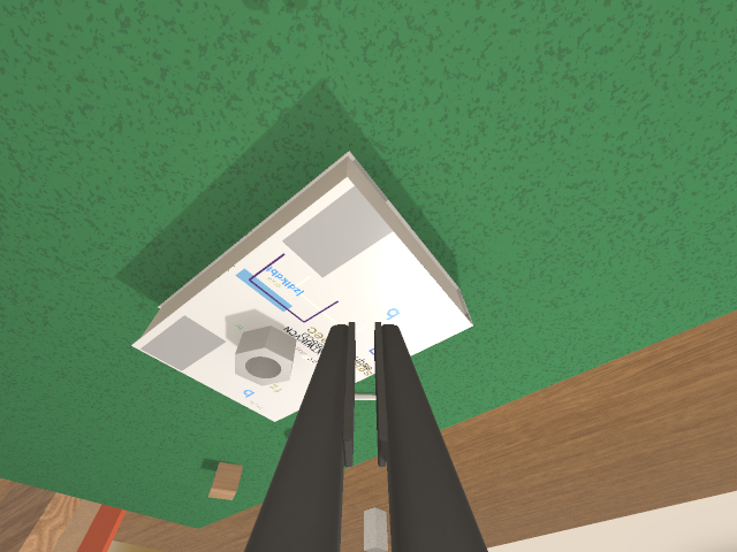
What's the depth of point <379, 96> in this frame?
Depth: 15.7 cm.
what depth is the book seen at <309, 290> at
Approximately 18.3 cm.
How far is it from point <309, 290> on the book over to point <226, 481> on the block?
Looks like 31.9 cm.
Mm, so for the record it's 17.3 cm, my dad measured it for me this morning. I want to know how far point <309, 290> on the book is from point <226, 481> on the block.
It's 17.3 cm, as stated.
